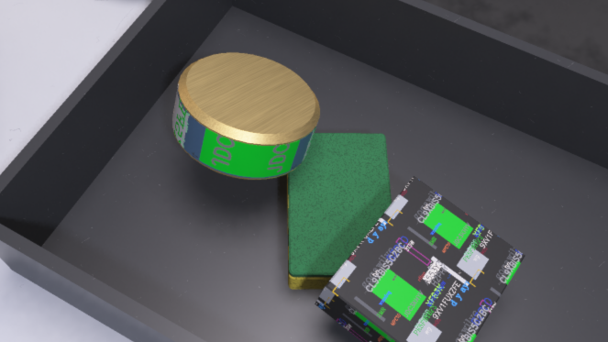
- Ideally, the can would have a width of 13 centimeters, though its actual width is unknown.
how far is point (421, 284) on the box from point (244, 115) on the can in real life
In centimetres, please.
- Estimated: 13.2 cm.
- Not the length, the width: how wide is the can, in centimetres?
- Roughly 8 cm.
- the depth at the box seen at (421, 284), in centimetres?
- The camera is 34.8 cm from the box seen at (421, 284).
